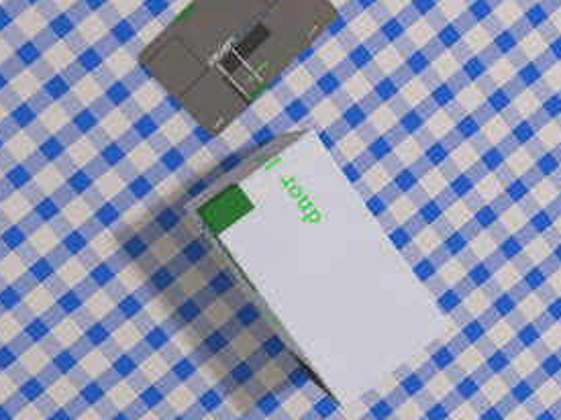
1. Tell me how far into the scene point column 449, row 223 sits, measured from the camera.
0.41 m
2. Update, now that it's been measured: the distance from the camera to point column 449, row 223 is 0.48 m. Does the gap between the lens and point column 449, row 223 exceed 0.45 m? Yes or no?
Yes
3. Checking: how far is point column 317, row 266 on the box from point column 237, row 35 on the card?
0.14 m
